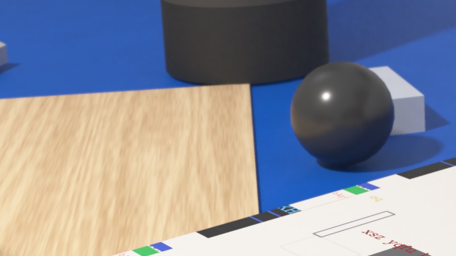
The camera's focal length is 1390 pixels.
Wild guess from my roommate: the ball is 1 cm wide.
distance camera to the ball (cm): 54.8
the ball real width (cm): 4.2
